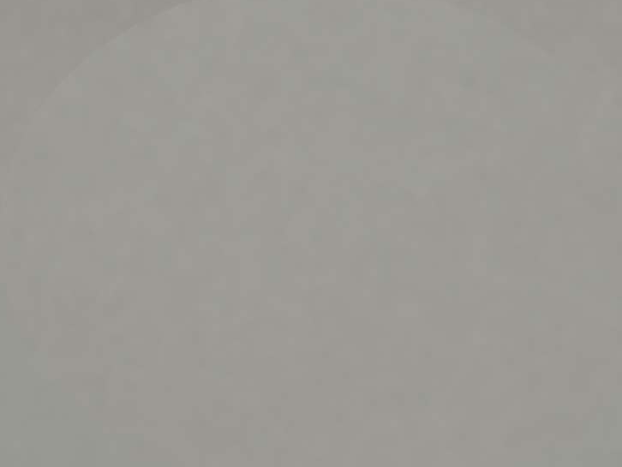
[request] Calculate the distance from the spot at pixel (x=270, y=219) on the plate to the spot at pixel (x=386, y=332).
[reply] 1.5 inches
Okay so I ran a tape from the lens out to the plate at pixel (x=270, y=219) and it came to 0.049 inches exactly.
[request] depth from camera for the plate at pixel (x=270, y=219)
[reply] It looks closer to 11.7 inches, so I'd double-check that 0.049 inches.
